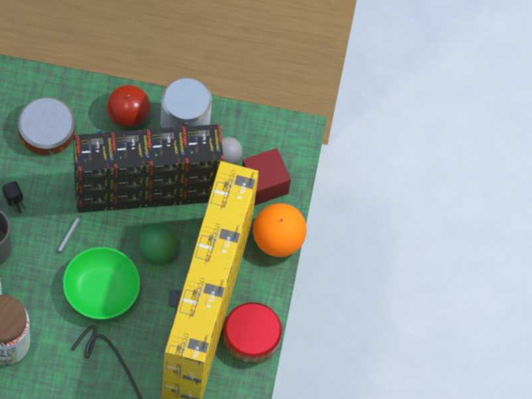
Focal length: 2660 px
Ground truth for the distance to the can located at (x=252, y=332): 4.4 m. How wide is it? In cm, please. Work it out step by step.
Distance = 440.0 cm (from the question)
Edge pixels: (223, 332), (281, 332)
Apparent size = 281 - 223 = 58 px
Actual size = distance * apparent size / focal length = 440.0 * 58 / 2660 = 9.6 cm
